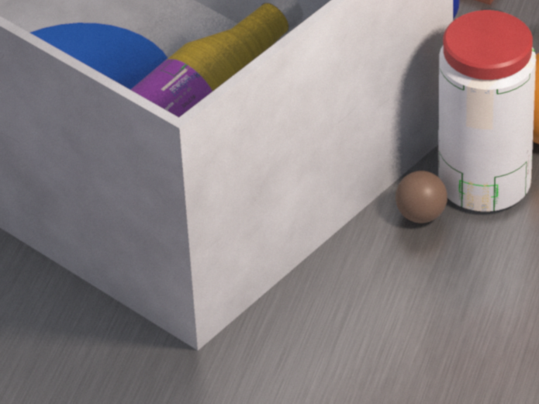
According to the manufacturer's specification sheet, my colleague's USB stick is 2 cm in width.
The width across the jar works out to 7 cm.
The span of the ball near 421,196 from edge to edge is 4 cm.
